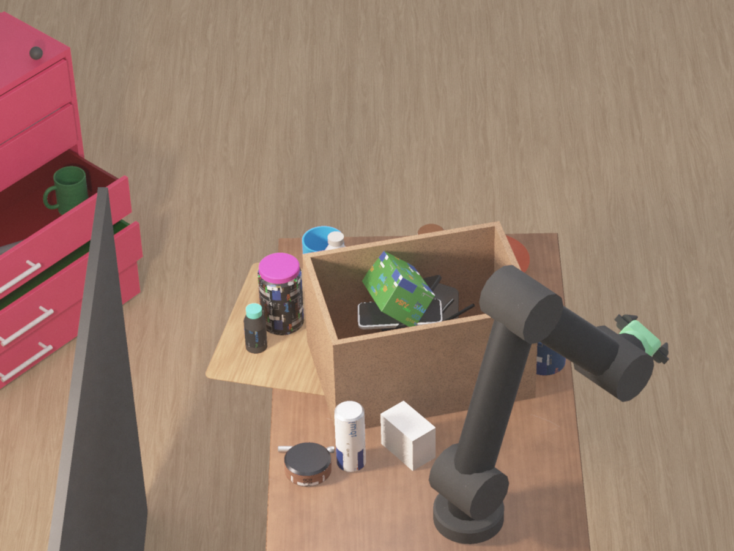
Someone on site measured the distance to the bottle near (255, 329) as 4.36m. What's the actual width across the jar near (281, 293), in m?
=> Roughly 0.08m.
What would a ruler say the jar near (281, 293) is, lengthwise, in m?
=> Roughly 0.16m.
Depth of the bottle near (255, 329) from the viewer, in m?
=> 4.36m.
